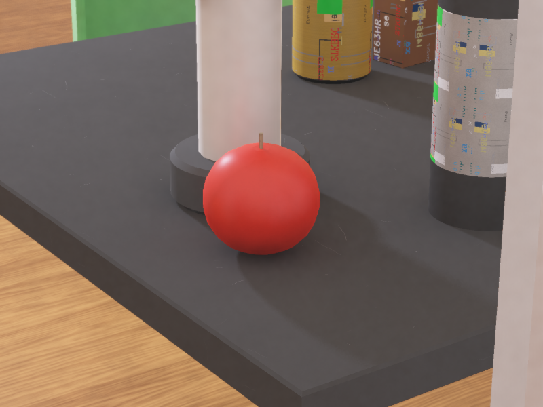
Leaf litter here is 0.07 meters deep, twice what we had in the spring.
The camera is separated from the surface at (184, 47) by 1.39 meters.
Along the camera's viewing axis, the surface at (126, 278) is 0.9 meters out.
